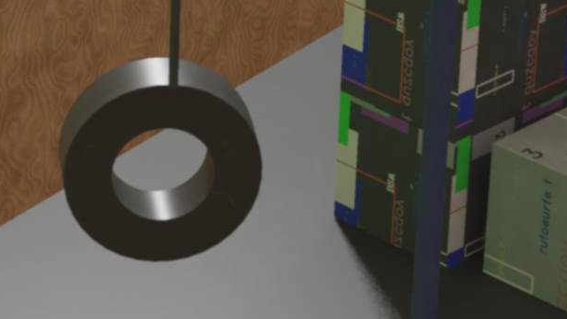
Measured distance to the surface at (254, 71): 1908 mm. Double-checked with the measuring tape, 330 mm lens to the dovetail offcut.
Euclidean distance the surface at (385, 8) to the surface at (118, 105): 296 mm.
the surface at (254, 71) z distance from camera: 1908 mm.
